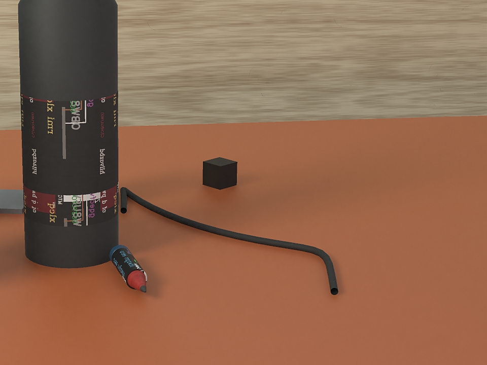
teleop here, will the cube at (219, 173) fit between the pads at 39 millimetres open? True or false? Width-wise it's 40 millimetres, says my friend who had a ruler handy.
false

